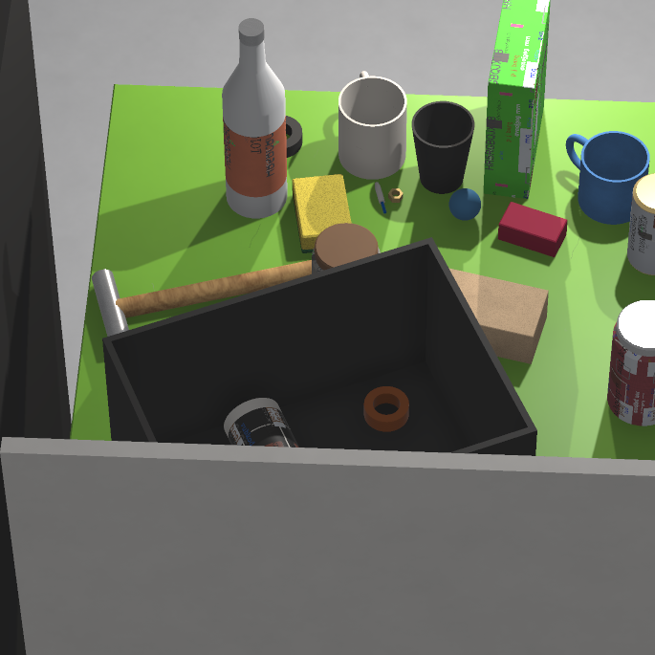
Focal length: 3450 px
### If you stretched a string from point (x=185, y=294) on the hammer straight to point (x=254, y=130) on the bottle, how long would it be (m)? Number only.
0.21

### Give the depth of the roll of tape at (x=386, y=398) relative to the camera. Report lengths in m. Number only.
4.07

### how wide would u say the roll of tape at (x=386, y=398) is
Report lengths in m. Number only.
0.05

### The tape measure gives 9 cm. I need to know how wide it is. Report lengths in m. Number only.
0.09

